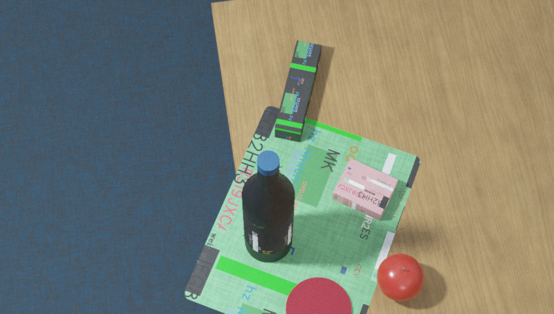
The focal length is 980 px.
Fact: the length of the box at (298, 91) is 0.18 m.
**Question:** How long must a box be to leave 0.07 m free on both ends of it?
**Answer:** 0.32 m

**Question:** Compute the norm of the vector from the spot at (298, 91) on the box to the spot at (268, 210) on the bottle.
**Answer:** approx. 0.33 m

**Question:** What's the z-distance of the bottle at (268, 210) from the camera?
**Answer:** approx. 1.4 m

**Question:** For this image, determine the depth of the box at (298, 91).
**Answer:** approx. 1.67 m

